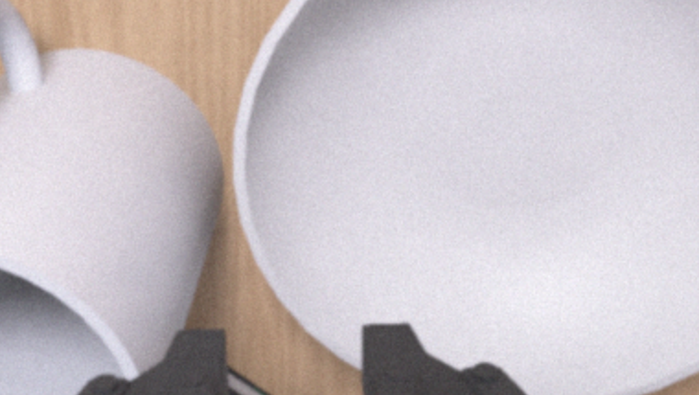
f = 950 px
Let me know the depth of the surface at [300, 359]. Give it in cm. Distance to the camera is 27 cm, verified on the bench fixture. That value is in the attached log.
27 cm
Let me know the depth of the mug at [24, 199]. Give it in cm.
roughly 16.6 cm
